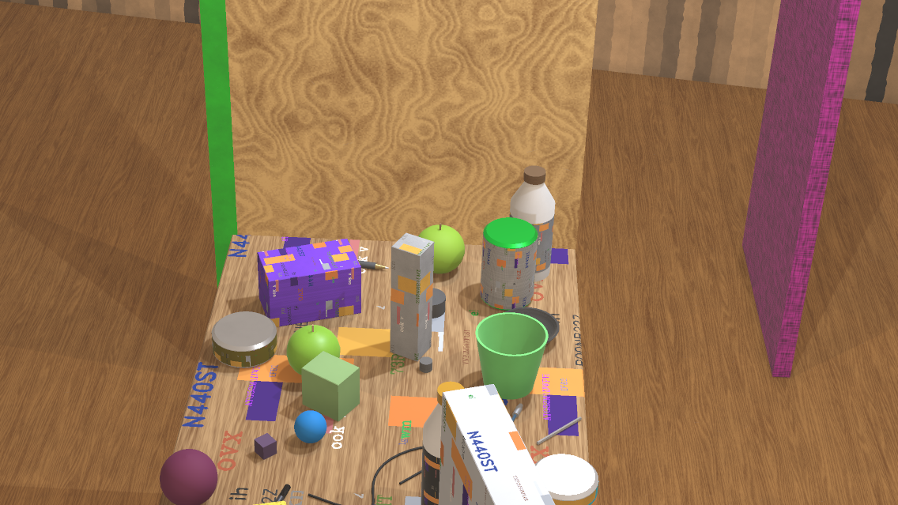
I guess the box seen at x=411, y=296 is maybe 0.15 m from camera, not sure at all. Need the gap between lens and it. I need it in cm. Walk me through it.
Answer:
Actual span: about 5.3 cm
Endpoints: (391, 296), (432, 297)
Apparent span = sqrt((432 - 391)^2 + (297 - 296)^2) = 41 px
Focal length: about 1550 px
Distance from the camera = focal length * actual span / apparent span = 1550 * 5.3 / 41 = 200.4 cm
